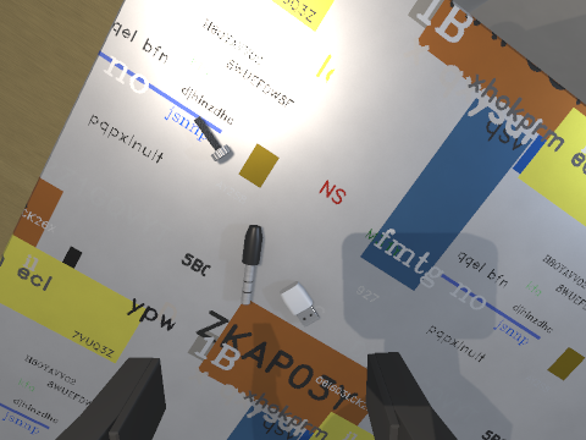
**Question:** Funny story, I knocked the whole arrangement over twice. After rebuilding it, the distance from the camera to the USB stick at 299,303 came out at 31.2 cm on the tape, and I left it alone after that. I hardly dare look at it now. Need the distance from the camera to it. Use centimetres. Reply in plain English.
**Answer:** It's 31.2 cm away.

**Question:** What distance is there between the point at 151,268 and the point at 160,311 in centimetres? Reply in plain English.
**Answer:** I get 4.1 cm.

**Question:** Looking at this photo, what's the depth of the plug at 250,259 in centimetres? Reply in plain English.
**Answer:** That's 29.9 cm.

